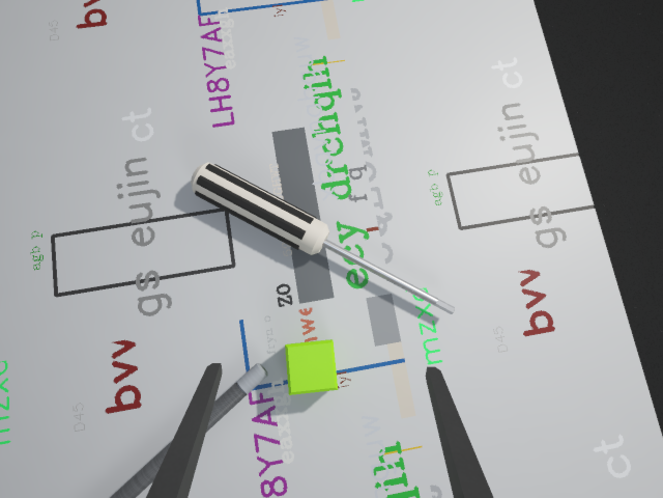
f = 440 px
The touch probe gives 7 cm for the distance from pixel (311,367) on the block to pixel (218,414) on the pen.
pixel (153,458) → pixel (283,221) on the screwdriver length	17 cm
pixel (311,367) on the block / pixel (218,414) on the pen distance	7 cm
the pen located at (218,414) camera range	28 cm
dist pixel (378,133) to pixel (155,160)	17 cm
